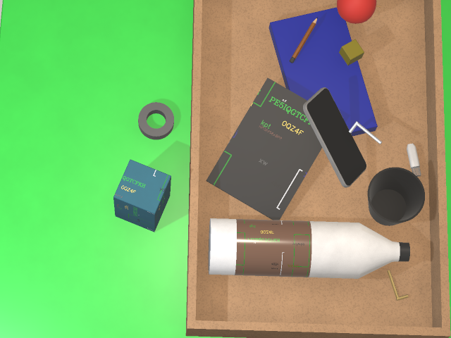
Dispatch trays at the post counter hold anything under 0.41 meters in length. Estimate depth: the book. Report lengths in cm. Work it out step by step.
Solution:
Actual span ~ 13.1 cm
Endpoints: (237, 129), (307, 170)
Apparent span = sqrt((307 - 237)**2 + (170 - 129)**2) = 81 px
Focal length ~ 1380 px
Depth = focal length * actual span / apparent span = 1380 * 13.1 / 81 = 223.2 cm
